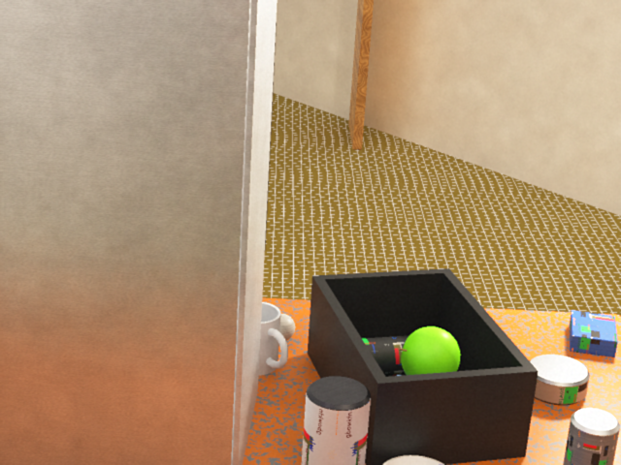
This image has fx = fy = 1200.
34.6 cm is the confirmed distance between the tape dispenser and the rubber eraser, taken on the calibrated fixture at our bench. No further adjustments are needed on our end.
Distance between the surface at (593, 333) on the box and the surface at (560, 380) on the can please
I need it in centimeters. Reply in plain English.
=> About 18.1 cm.
